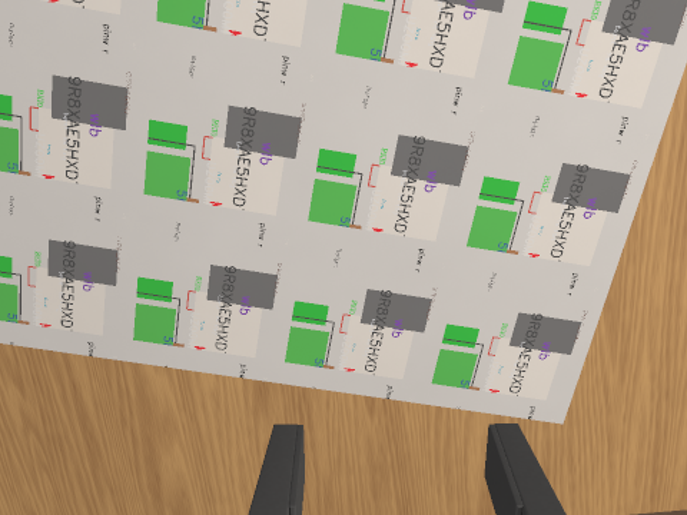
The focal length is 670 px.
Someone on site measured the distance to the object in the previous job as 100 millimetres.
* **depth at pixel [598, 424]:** 336 millimetres
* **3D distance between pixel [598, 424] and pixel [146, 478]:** 230 millimetres
